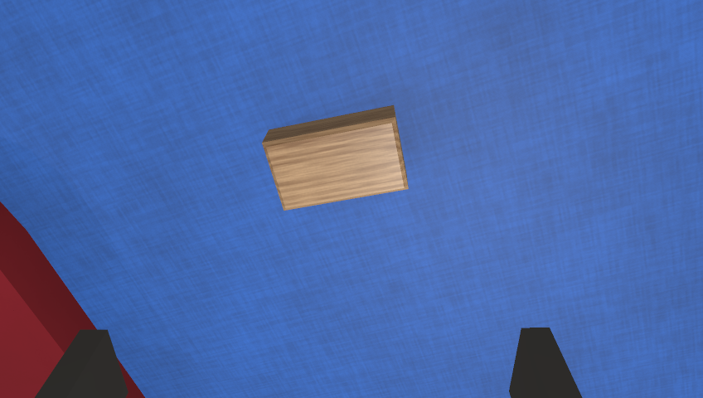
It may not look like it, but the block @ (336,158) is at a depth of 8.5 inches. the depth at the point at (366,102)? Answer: 8.8 inches
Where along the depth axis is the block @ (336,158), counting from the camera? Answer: 8.5 inches
